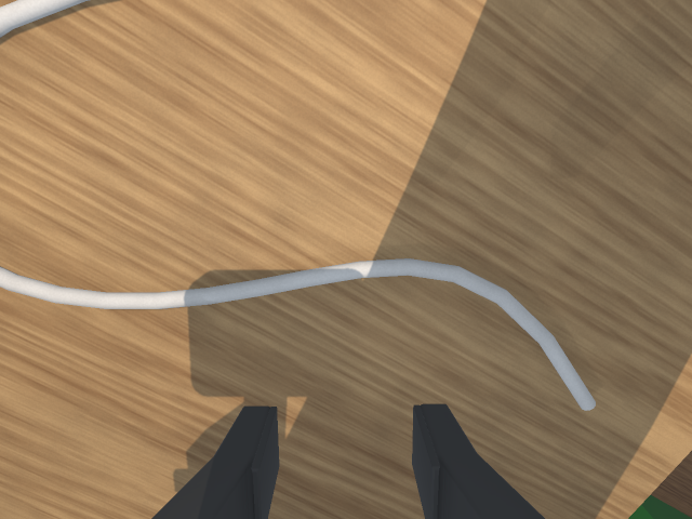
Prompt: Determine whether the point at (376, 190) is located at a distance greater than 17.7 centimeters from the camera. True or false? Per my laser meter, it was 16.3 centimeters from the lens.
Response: false

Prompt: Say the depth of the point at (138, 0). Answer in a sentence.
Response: The camera is separated from the point at (138, 0) by 14.4 centimeters.

